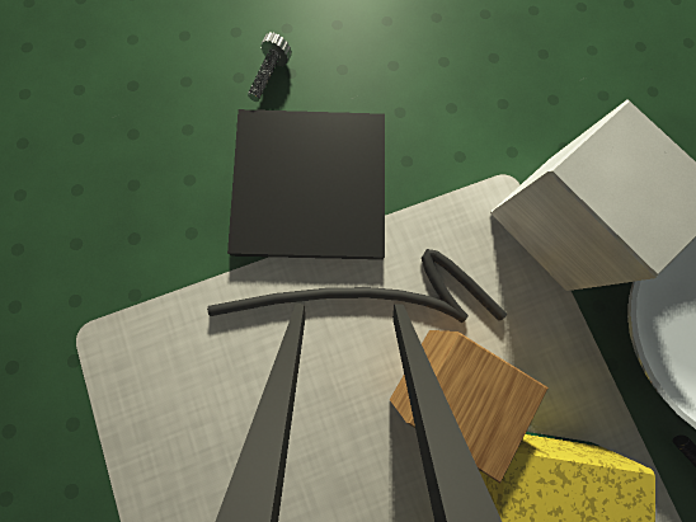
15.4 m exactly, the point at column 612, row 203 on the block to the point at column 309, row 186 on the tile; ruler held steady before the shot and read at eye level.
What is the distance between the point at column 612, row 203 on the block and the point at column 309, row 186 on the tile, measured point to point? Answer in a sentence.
I think there's been a mix-up: it looks like 15.4 centimeters, not 15.4 m.
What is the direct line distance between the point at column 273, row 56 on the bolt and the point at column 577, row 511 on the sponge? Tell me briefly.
approx 29.6 centimeters
